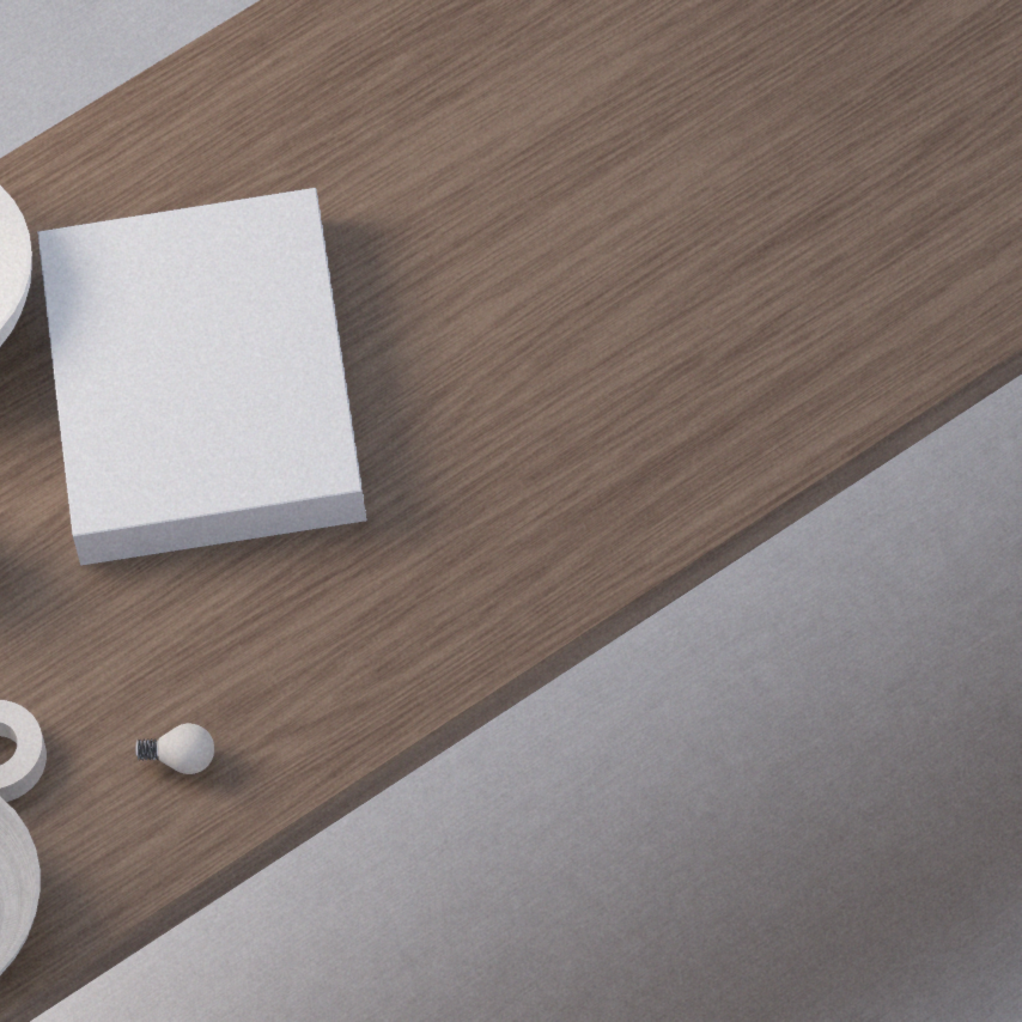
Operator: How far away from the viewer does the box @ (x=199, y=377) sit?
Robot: That's 3.24 meters.
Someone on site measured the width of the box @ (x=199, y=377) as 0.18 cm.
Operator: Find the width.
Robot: About 0.18 meters, going by the photo. Is 0.18 cm a typo?
